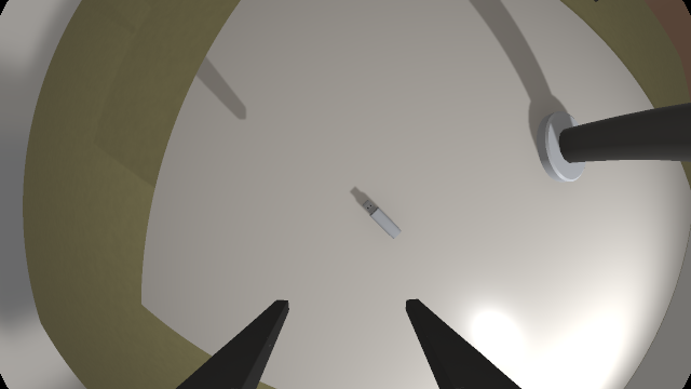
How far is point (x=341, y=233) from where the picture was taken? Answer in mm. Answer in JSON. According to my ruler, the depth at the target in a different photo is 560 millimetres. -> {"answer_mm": 244}
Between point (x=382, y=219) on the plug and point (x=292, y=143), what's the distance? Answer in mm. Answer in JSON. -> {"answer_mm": 120}
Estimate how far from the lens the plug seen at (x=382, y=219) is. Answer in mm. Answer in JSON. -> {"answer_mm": 228}
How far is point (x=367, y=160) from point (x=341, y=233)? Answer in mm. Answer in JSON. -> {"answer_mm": 79}
